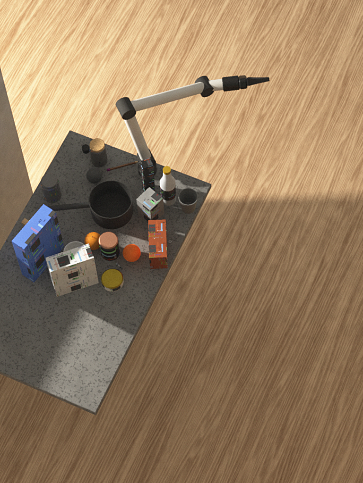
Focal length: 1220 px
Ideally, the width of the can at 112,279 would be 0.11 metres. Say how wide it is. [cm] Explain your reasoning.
Depth: about 463.1 cm
Endpoints: (101, 279), (123, 279)
Span in the image = 123 - 101 = 22 px
Physical span = depth * span in the image / focal length = 463.1 * 22 / 1220 = 8.4 cm
